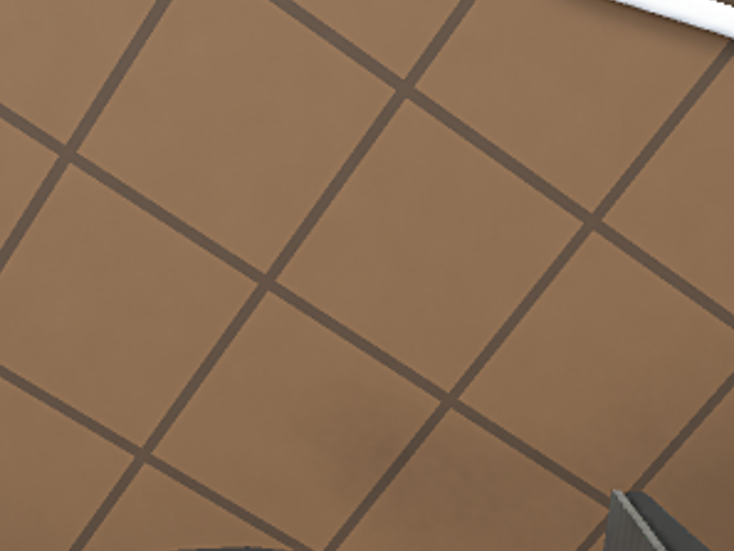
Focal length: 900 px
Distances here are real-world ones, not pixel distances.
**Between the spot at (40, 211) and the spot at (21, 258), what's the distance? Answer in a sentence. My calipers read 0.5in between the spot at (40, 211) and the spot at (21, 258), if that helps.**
The distance from the spot at (40, 211) to the spot at (21, 258) is 0.5in.

